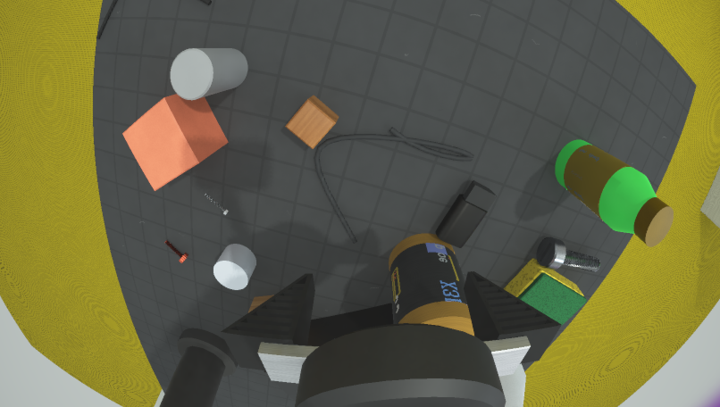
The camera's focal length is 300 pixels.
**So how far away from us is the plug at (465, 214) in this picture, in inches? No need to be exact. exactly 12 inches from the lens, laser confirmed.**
12 inches

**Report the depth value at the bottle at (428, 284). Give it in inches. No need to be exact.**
11 inches

